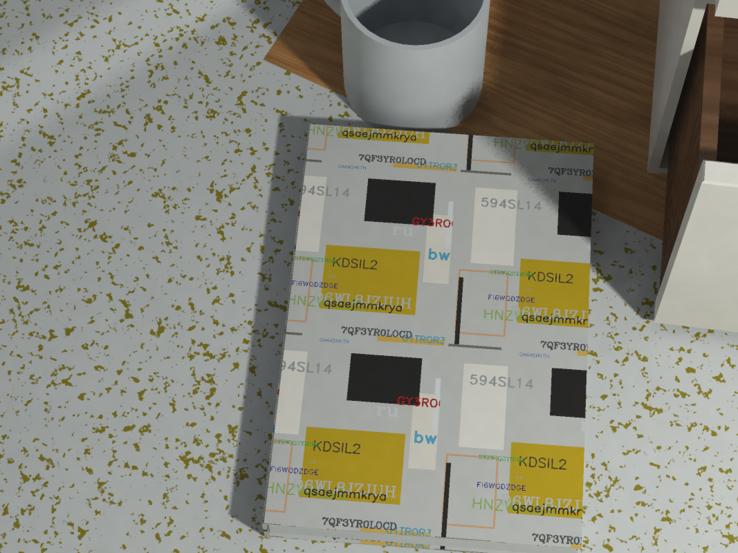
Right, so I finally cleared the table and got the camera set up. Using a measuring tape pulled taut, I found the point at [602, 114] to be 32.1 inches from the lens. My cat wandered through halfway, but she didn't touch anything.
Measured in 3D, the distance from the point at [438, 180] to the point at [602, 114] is 3.7 inches.
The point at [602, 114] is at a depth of 32.1 inches.
